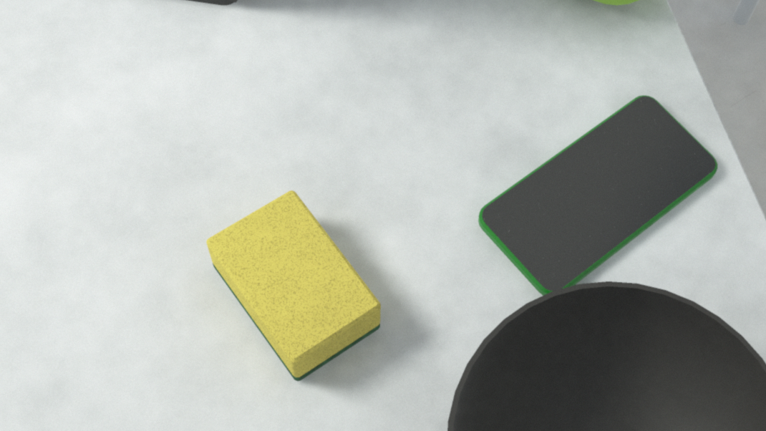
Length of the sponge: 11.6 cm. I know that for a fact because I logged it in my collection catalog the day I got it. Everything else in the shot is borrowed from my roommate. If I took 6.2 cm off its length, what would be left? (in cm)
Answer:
5.4 cm
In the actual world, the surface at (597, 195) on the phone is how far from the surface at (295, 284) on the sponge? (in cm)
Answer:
~24.2 cm
